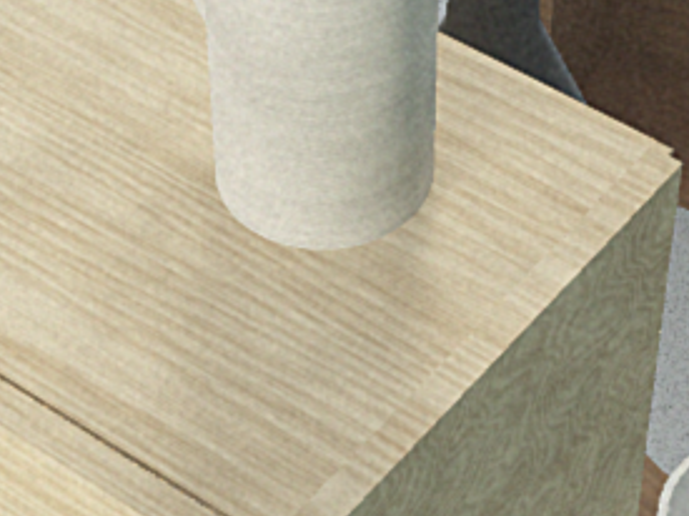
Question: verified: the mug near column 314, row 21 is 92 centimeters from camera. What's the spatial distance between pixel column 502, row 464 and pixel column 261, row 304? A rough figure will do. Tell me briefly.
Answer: As the crow flies, pixel column 502, row 464 to pixel column 261, row 304 is 12 centimeters.

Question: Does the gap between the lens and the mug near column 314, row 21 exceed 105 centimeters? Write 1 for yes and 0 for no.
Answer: 0

